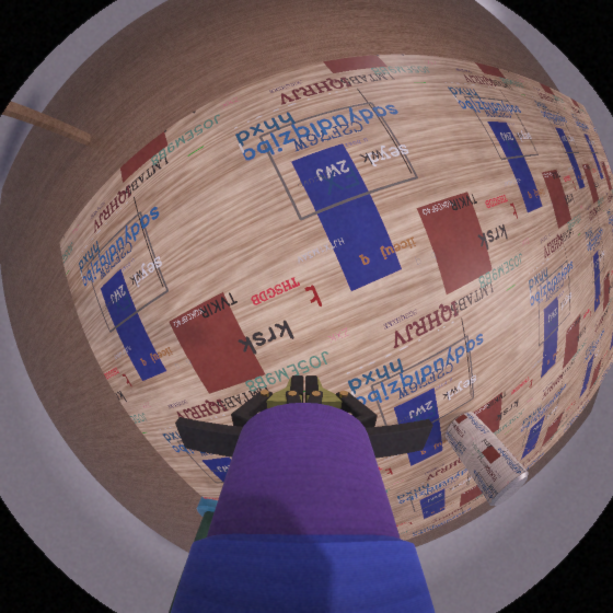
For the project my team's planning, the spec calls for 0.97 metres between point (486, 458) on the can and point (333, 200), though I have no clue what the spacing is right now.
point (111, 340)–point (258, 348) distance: 0.21 metres
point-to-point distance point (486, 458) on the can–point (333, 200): 0.31 metres
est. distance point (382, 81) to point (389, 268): 0.23 metres
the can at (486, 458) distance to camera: 0.15 metres
